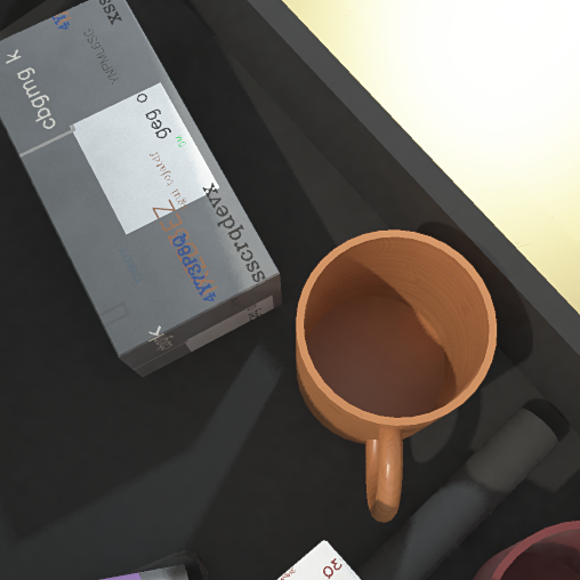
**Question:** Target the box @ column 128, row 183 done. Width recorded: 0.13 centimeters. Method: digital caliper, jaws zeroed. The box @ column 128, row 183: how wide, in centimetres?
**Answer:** 0.13 centimeters can't be right. It looks like about 8 centimeters.

